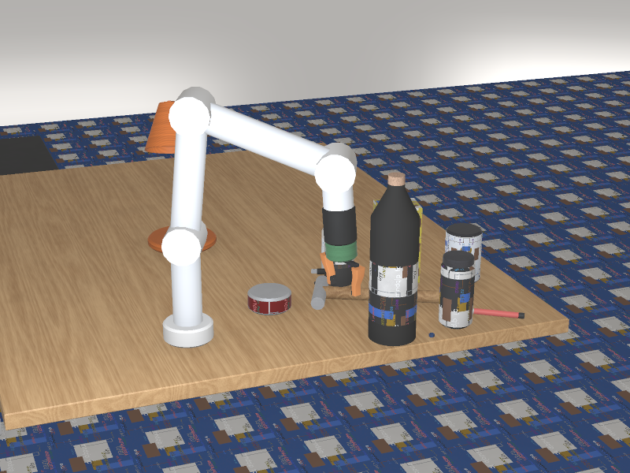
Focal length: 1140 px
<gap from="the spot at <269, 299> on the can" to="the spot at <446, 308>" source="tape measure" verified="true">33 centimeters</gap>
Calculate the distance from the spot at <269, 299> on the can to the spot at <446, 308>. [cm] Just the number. 33
